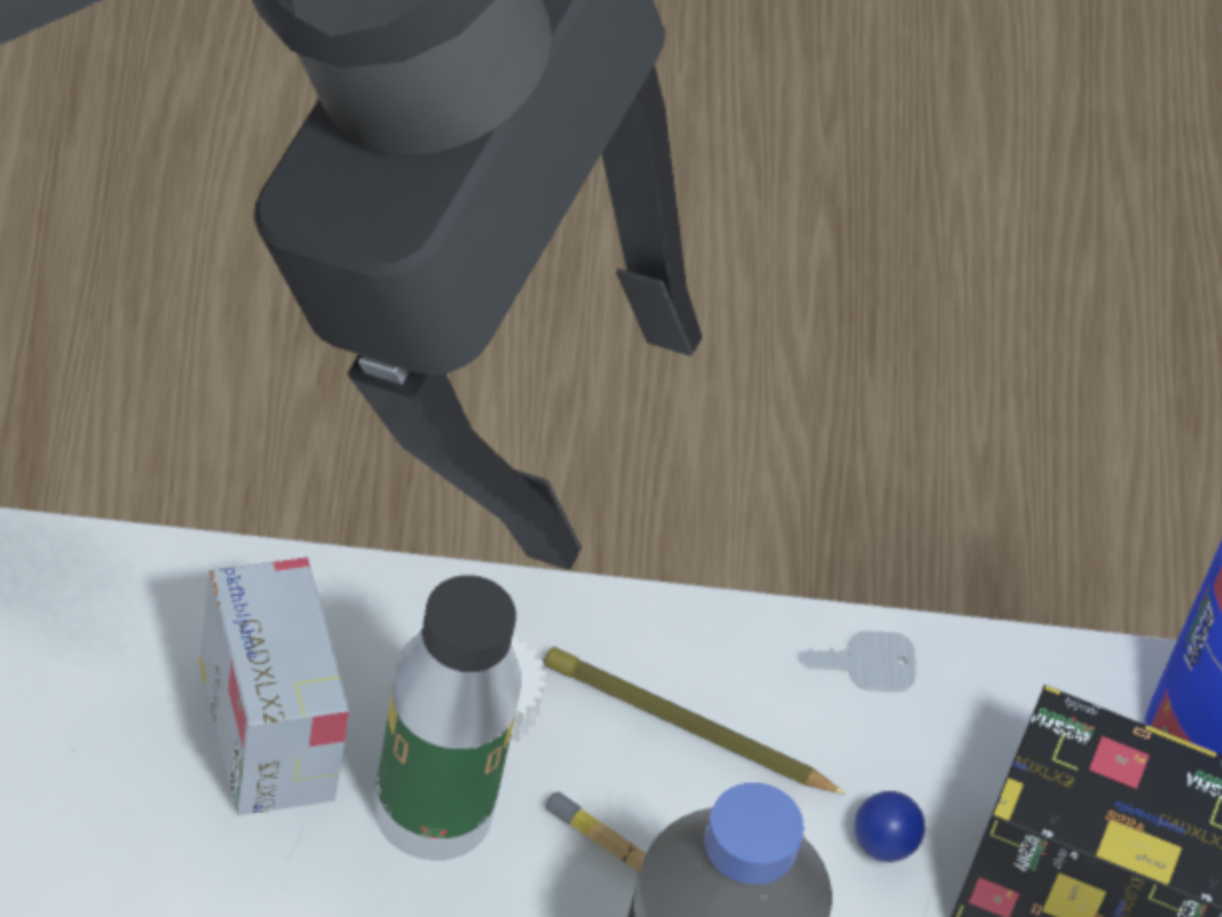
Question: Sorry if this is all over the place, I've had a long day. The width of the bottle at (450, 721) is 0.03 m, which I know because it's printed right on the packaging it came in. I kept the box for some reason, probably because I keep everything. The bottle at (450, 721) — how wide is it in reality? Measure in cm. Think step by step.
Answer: Real span = 3.0 cm (from the question)
So the width is 3.0 cm.
